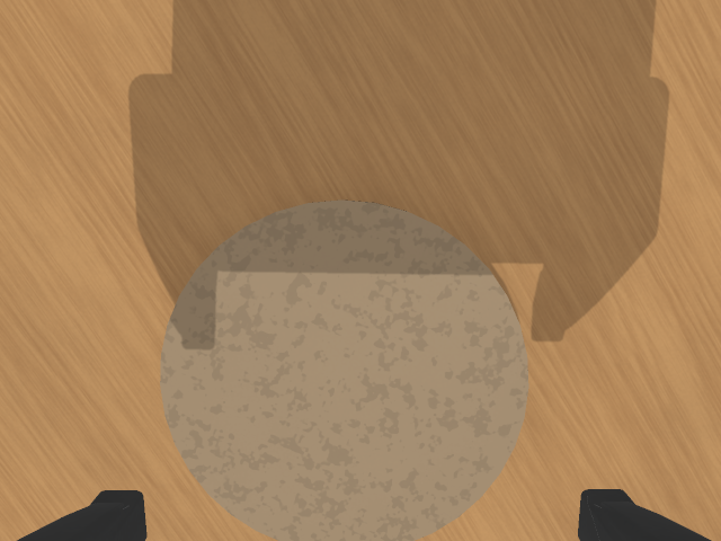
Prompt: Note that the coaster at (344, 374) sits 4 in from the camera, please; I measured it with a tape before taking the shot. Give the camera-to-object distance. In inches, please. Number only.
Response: 4

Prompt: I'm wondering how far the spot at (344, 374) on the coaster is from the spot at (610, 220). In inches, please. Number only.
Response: 2.4

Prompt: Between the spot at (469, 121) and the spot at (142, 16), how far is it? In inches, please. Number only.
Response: 2.6

